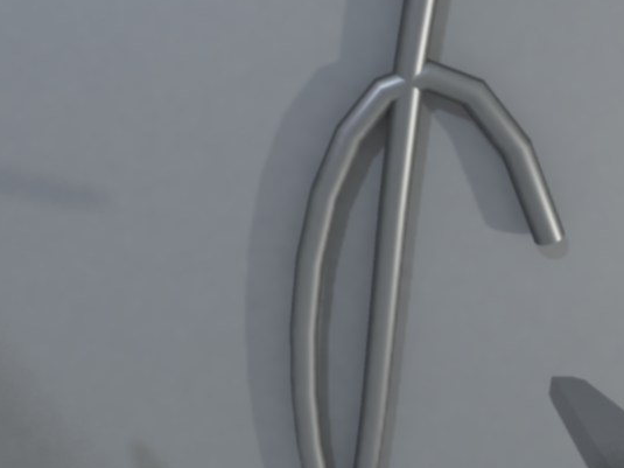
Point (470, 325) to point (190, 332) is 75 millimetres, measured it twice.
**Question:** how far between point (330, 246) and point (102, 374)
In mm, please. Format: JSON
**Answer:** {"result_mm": 75}

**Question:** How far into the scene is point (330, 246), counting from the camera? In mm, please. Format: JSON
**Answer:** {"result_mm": 185}

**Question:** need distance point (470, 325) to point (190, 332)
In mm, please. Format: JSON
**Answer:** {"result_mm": 75}

